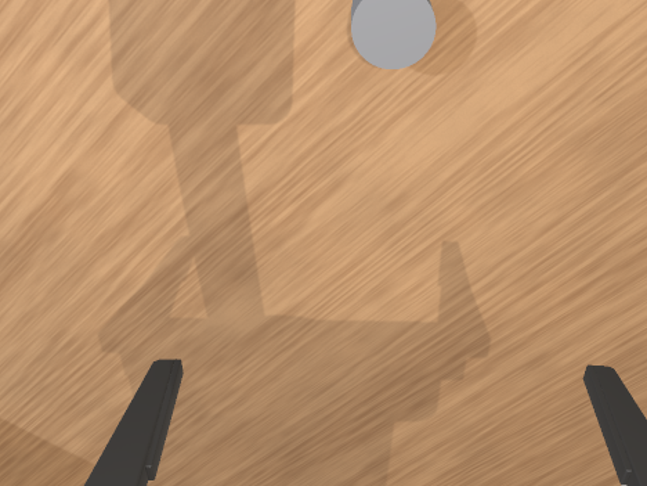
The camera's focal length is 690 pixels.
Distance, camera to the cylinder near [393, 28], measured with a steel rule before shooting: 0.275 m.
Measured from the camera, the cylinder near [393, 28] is 0.275 m away.
